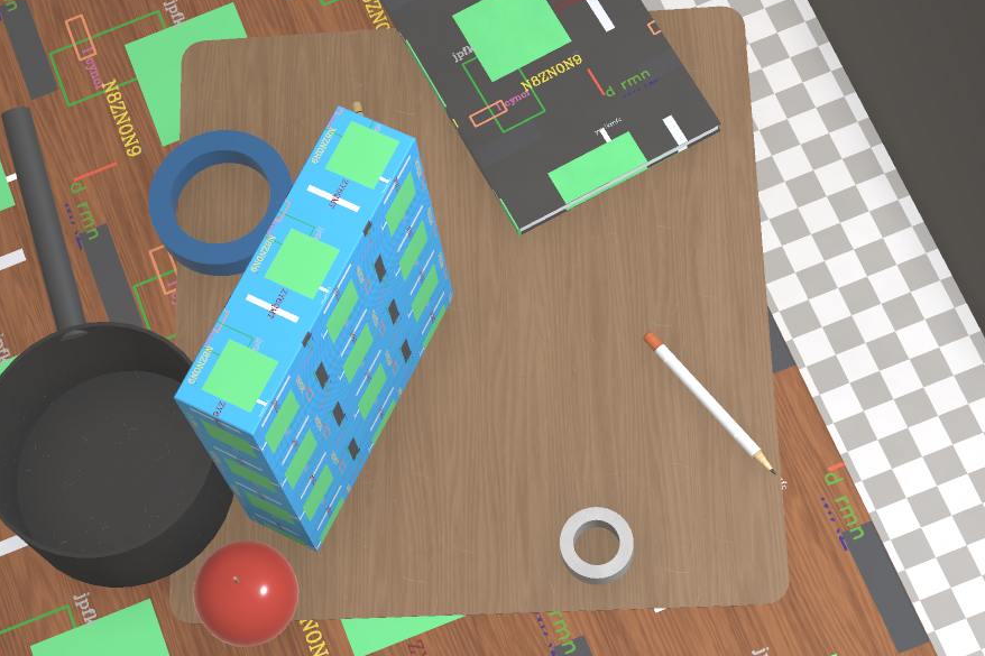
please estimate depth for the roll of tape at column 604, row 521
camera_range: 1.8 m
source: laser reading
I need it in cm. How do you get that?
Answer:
Distance from the camera ≈ 180.0 cm (your figure)
No estimate is needed, so the answer is 180.0 cm.
